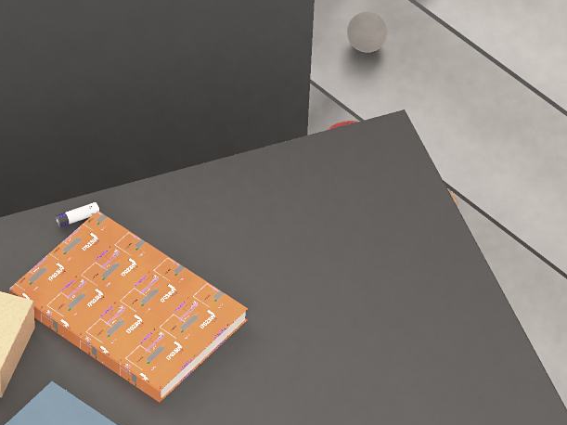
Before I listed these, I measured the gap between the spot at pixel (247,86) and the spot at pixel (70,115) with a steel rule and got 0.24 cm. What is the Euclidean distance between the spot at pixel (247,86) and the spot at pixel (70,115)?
Roughly 0.24 meters. The 0.24 cm figure must have the wrong number or unit.

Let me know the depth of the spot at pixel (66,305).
around 3.78 meters

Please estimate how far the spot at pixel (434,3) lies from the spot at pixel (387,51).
around 0.35 meters

